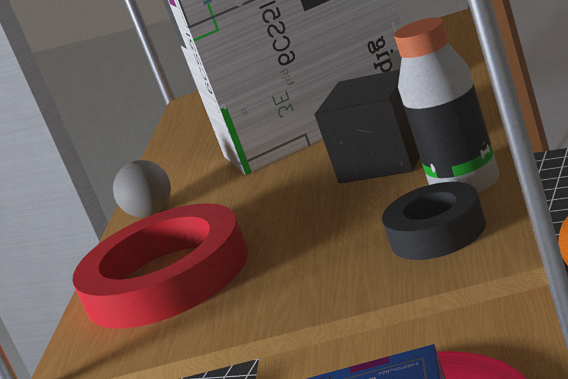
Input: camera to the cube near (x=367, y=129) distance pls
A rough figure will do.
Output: 0.73m
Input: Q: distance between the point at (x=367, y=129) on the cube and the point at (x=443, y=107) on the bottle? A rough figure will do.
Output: 0.09m
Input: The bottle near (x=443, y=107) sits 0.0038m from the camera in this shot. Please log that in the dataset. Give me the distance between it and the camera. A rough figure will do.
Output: About 0.65m, going by the photo. Is 0.0038m a typo?
